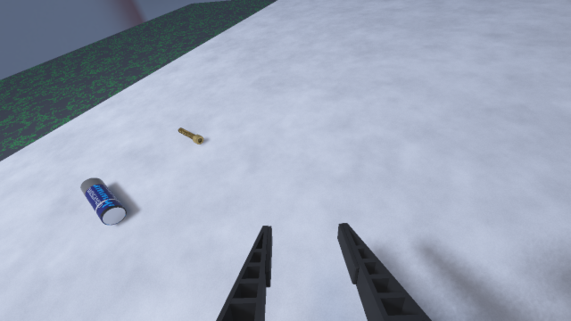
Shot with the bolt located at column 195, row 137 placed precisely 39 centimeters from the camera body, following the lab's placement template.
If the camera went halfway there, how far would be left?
It works out to 19.5 centimeters.
